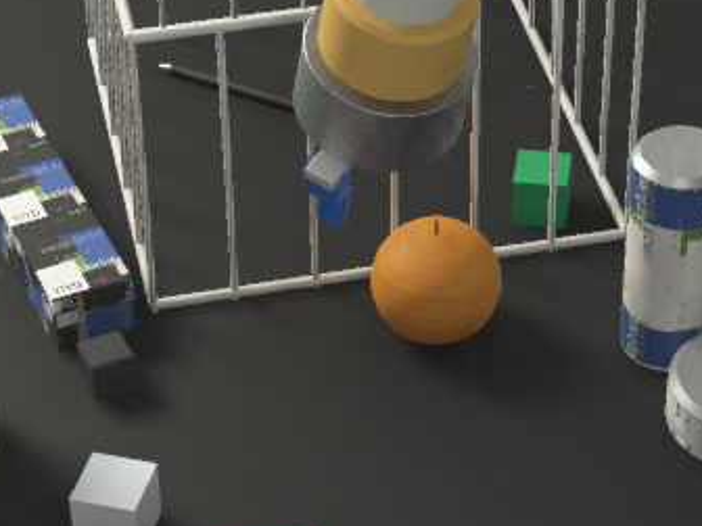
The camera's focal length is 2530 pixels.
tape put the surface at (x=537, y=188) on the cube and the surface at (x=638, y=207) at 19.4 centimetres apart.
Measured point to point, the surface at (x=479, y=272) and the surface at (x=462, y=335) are 4.8 centimetres apart.
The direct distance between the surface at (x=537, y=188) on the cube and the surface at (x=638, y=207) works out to 19.4 centimetres.
